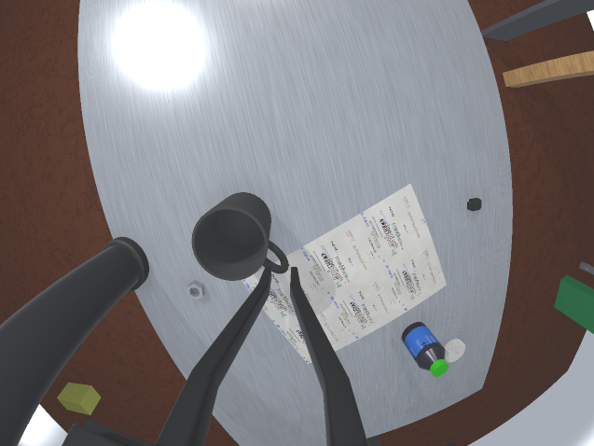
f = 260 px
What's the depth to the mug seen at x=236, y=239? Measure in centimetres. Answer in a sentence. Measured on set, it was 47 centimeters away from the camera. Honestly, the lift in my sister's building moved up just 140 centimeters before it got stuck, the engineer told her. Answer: In camera coordinates, the mug seen at x=236, y=239 has a depth of 47 cm.
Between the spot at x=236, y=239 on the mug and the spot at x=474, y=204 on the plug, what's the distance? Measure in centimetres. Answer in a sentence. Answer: A straight line from the spot at x=236, y=239 on the mug to the spot at x=474, y=204 on the plug would be 51.2 cm long.
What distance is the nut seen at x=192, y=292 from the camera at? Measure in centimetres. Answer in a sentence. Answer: The z-distance from the camera to the nut seen at x=192, y=292 is 48.8 cm.
